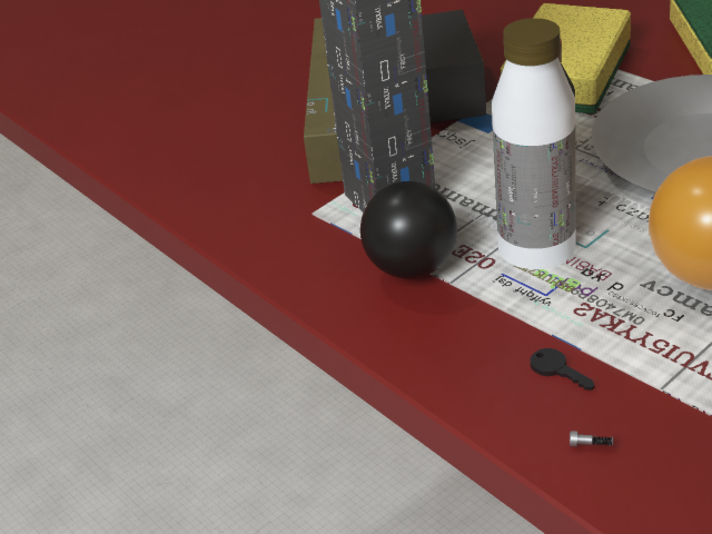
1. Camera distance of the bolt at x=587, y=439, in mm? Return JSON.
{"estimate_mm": 630}
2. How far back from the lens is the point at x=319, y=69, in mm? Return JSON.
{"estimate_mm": 897}
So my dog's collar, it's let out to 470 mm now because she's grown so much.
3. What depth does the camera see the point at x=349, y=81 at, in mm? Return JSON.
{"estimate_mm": 754}
